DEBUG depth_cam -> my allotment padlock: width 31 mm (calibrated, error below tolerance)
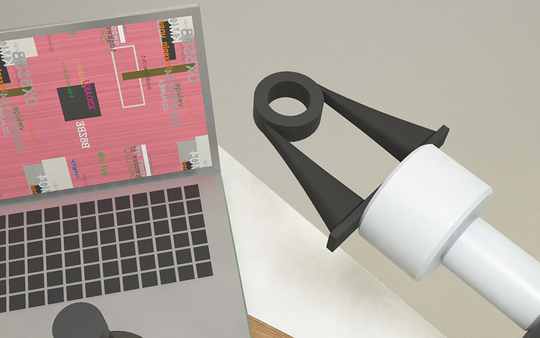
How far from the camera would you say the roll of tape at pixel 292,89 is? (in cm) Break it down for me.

Physical size ≈ 5.0 cm
Edge pixels: (253, 99), (322, 112)
Apparent size = √((322 - 253)² + (112 - 99)²) = 70 px
Focal length ≈ 730 px
Depth = focal length × physical size / apparent size = 730 × 5.0 / 70 = 52.1 cm
